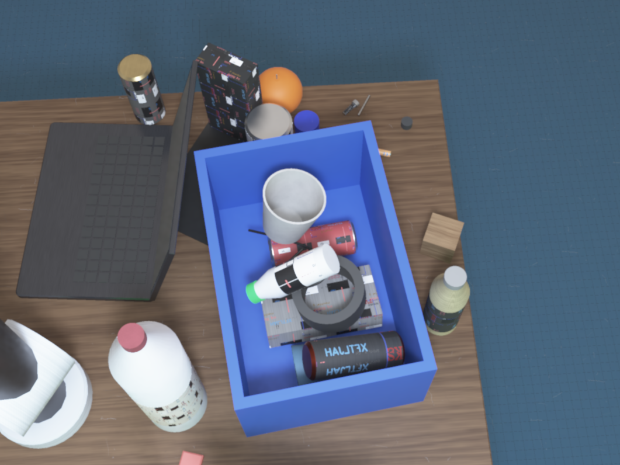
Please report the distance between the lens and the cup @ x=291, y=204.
48.4 inches
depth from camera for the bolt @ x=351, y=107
55.5 inches
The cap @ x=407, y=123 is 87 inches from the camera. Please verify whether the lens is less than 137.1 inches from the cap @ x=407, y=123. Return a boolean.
true
